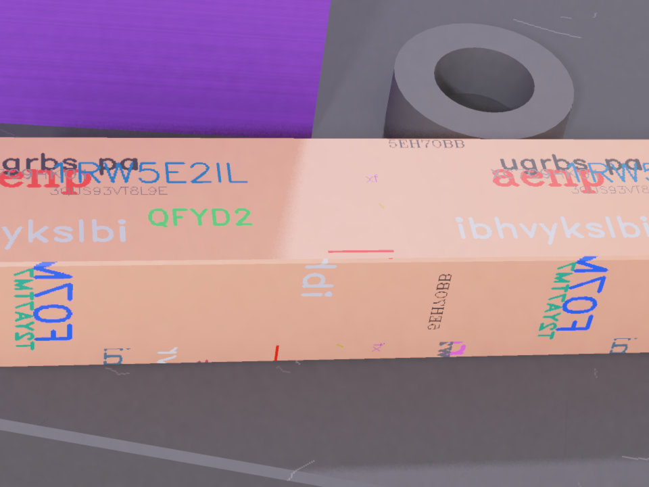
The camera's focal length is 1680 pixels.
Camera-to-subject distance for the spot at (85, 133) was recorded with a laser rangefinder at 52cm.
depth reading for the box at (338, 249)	44cm
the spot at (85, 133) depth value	52cm
